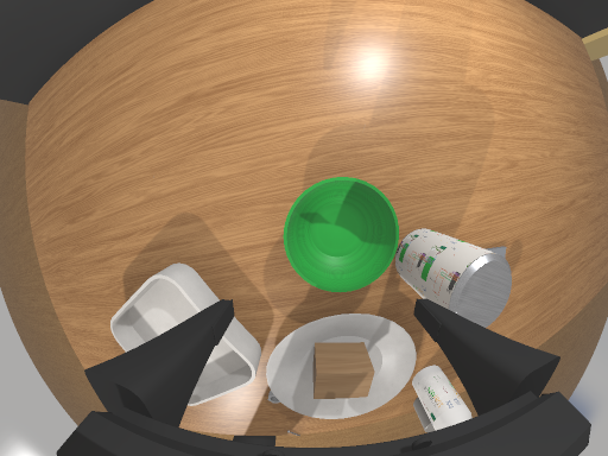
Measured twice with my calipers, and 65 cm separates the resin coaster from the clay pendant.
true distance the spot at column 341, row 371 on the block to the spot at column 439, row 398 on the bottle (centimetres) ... 16
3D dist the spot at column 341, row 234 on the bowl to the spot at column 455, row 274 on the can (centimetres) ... 13
